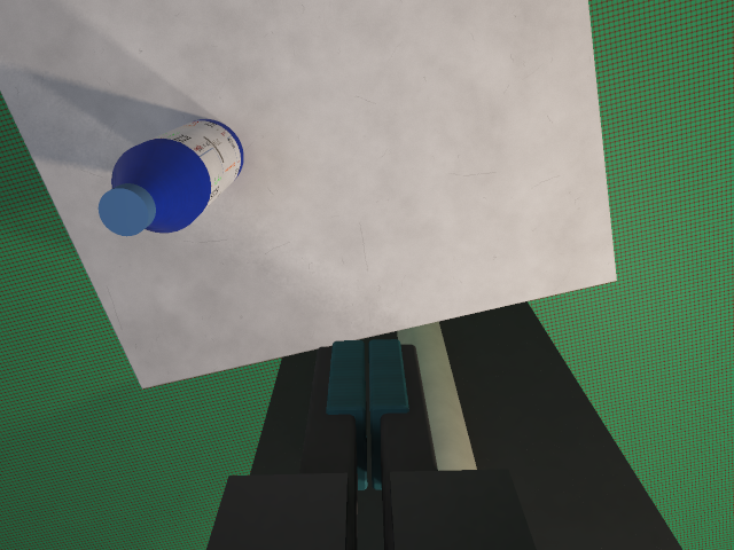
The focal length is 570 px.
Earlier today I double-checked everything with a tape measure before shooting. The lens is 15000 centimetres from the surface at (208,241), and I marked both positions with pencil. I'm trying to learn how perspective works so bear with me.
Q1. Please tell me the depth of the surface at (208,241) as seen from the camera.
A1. That 15000 centimetres doesn't fit this picture. I'd estimate 56 centimetres.

